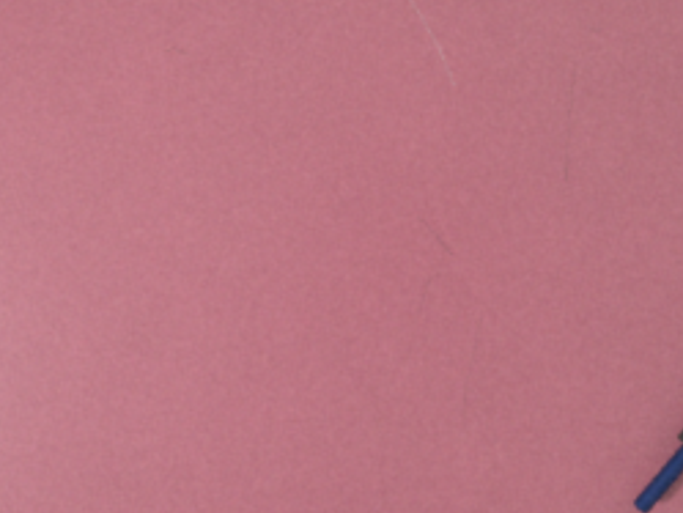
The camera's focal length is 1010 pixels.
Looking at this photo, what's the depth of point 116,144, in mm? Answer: Roughly 231 millimeters
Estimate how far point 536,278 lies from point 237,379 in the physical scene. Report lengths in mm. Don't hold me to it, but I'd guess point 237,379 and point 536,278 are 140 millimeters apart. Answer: Roughly 72 millimeters
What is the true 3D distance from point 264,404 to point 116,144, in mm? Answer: Roughly 68 millimeters
